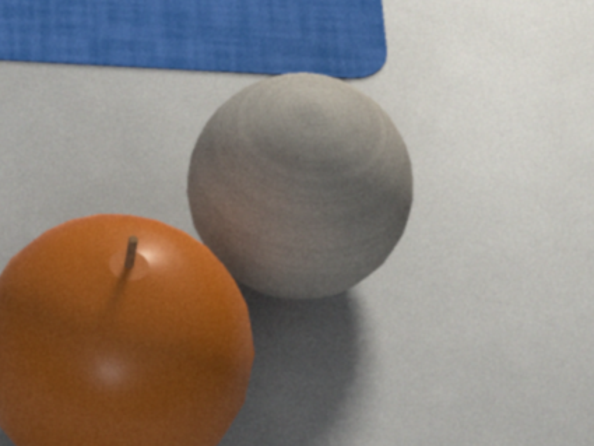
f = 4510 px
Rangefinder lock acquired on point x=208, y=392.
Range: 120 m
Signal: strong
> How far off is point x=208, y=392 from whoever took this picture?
It looks closer to 118.2 cm, so I'd double-check that 120 m.
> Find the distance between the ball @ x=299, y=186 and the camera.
I'd estimate 123 cm.
